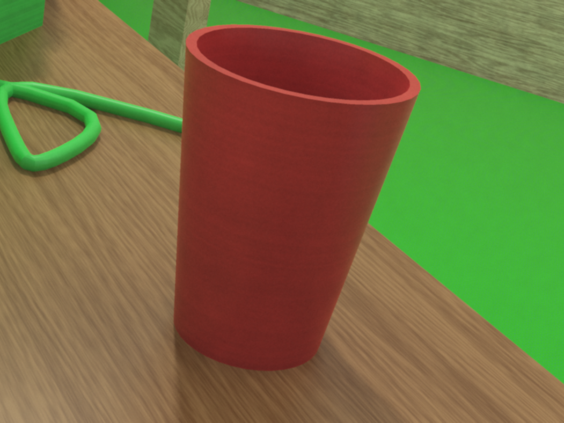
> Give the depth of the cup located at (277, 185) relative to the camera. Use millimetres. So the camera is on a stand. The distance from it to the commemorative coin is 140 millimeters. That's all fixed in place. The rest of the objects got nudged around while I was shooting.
270 millimeters
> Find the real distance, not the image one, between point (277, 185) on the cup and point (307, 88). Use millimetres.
59 millimeters
